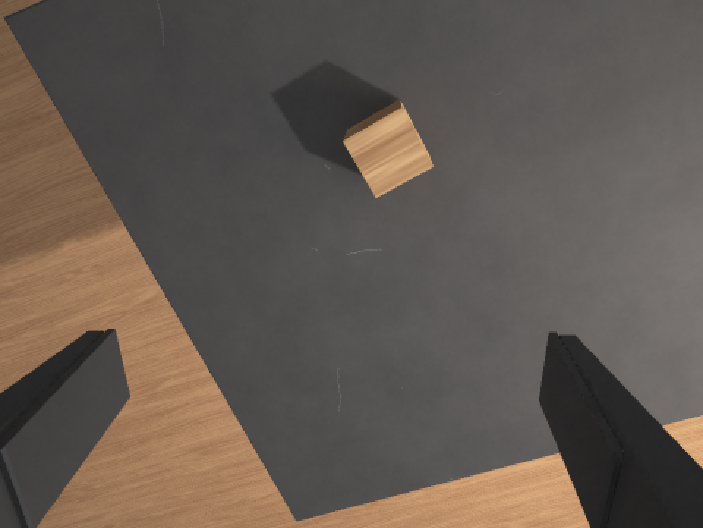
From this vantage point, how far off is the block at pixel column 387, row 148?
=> 15 inches.
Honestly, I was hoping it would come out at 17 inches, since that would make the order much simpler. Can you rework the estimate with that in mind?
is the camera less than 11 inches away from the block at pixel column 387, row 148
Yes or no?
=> No.
